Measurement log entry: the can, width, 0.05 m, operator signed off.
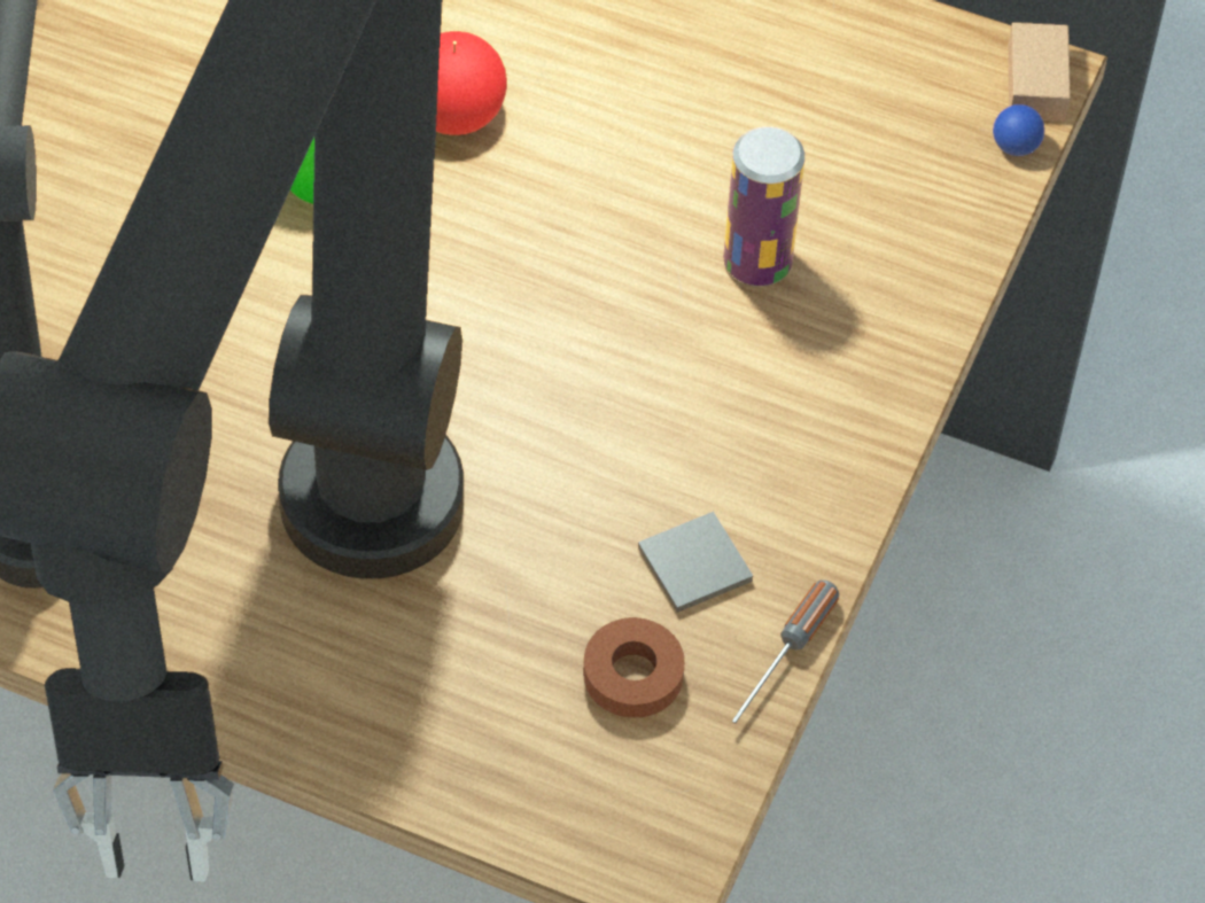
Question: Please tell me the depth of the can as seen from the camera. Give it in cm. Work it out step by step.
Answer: Real span ≈ 5.0 cm (as stated)
Opposite edges: (728, 202), (797, 210)
Span in the image = √((797 − 728)² + (210 − 202)²) = 69 px
Focal length ≈ 3510 px
Distance from the camera = focal length × real span ÷ span in the image = 3510 × 5.0 ÷ 69 = 254.3 cm
